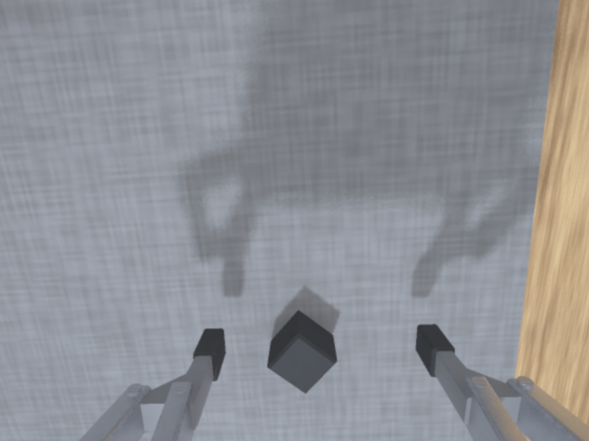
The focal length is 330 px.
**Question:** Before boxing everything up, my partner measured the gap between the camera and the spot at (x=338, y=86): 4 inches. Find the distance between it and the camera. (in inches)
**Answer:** 4

